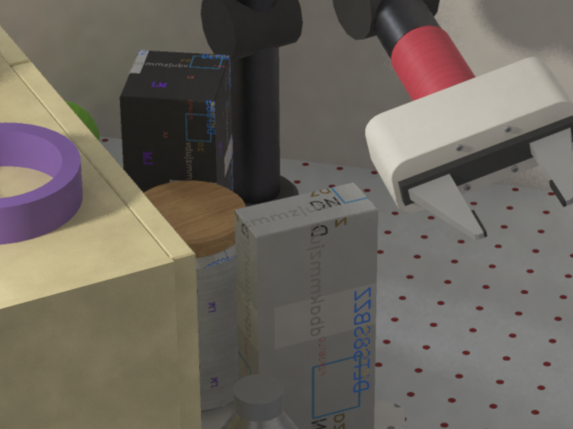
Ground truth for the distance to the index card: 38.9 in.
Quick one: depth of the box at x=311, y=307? 54.8 in.
